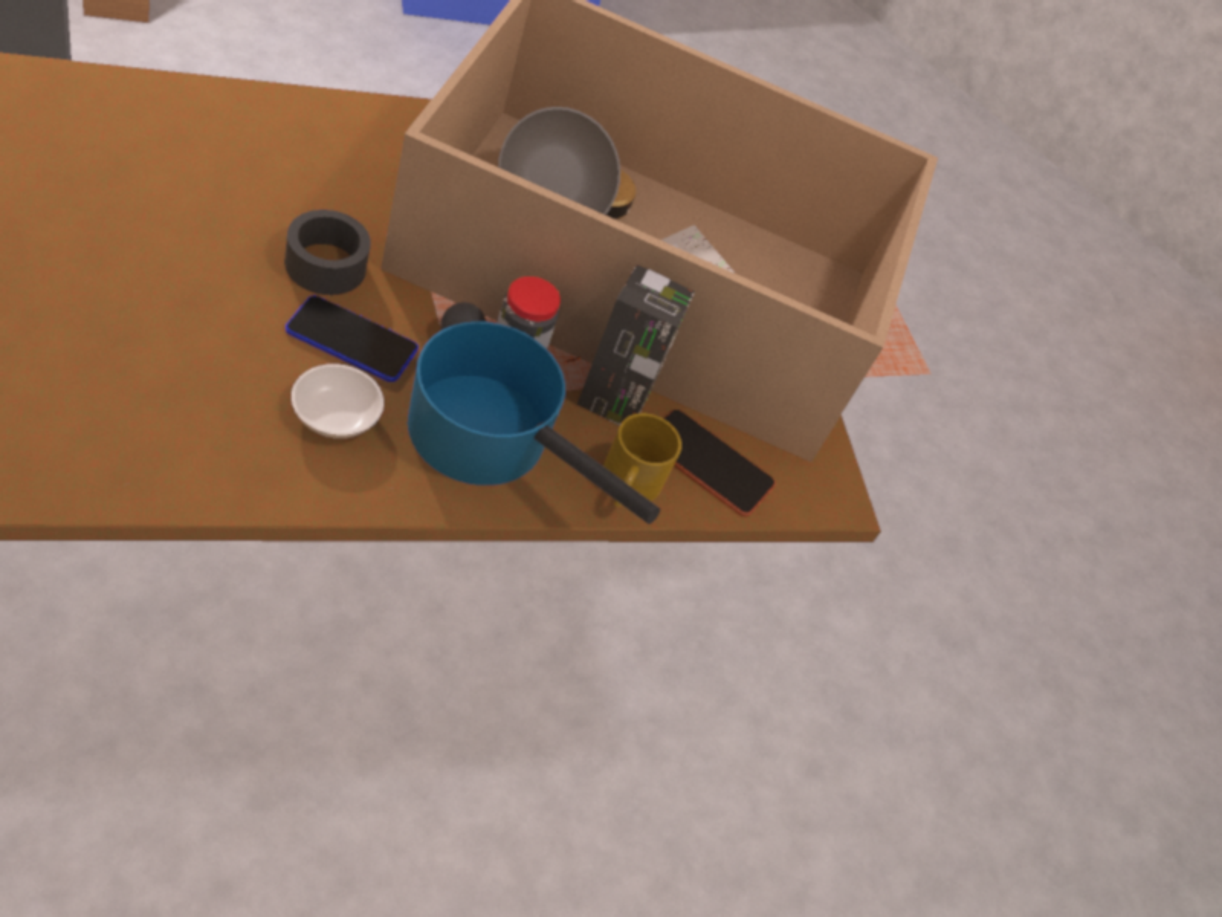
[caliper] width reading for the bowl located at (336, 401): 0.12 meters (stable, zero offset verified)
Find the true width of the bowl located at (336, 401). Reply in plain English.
0.12 meters
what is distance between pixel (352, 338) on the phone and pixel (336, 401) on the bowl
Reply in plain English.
I get 0.11 meters.
